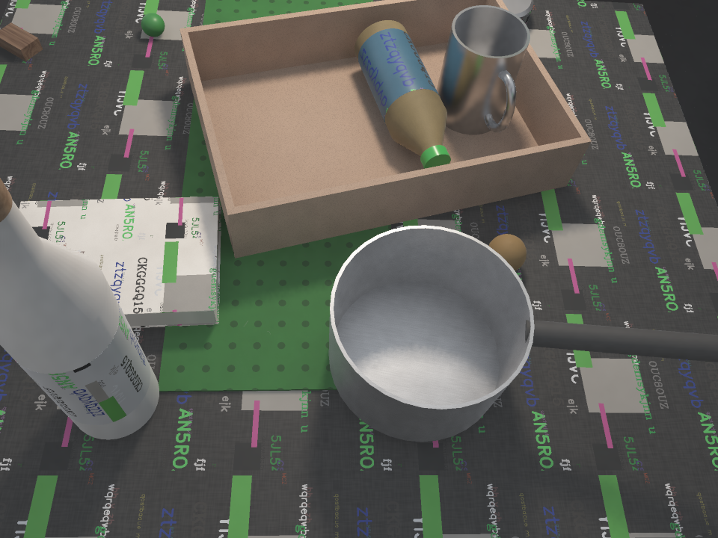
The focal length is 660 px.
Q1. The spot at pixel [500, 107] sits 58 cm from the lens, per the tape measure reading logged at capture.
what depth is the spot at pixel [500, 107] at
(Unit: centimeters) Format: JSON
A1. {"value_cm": 58}

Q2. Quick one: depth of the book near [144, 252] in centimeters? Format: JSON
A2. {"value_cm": 48.6}

